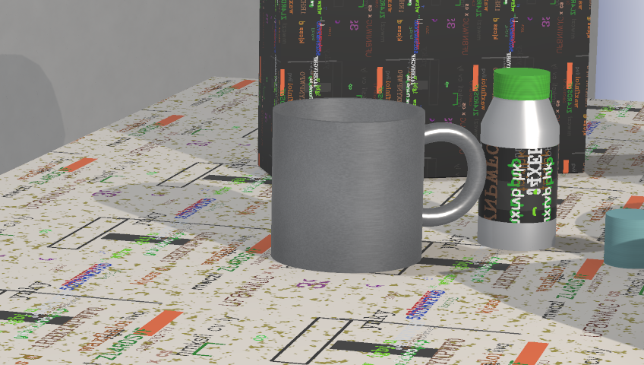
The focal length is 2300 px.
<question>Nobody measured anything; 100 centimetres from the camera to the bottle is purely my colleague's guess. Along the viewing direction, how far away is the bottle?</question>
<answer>121.1 centimetres</answer>
